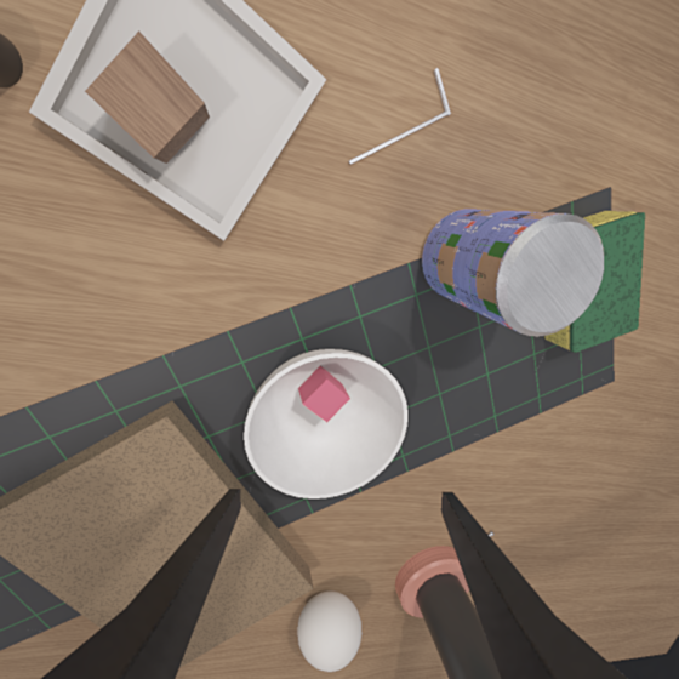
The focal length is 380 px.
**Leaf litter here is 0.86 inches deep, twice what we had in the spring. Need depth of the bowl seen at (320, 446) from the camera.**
About 13.6 inches from the camera.

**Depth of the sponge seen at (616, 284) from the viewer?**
Depth: 13 inches.

